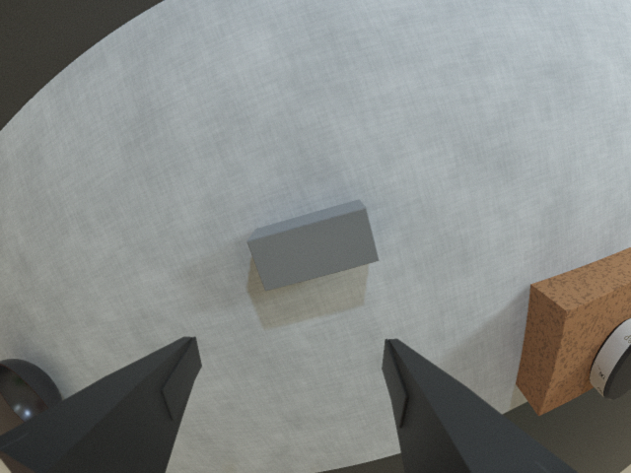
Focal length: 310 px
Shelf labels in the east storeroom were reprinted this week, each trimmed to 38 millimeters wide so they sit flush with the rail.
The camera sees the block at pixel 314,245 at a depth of 201 millimeters.
